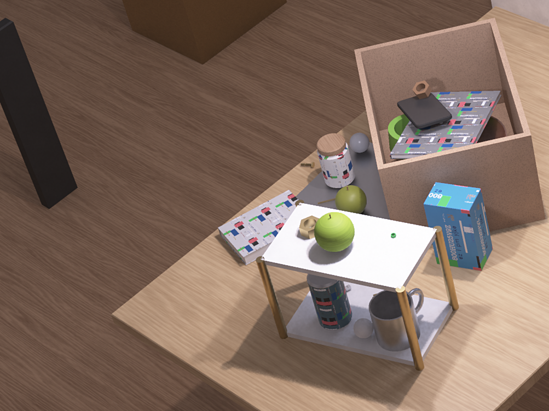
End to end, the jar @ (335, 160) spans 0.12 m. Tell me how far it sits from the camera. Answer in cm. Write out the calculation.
Physical size = 12.0 cm (as stated)
Opposite edges: (328, 134), (342, 187)
Apparent size = √((342 - 328)² + (187 - 134)²) = 55 px
Focal length ≈ 1810 px
Depth = focal length · physical size / apparent size = 1810 · 12.0 / 55 = 394.9 cm
